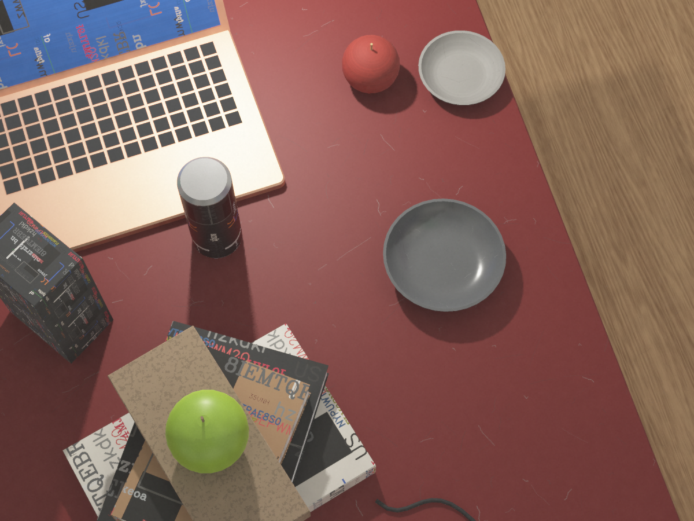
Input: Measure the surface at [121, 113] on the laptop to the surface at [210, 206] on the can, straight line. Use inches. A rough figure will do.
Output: 9 inches
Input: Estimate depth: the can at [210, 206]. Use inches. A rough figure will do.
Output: 46 inches
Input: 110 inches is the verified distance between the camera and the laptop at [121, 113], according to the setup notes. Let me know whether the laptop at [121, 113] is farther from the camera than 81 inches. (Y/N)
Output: Y
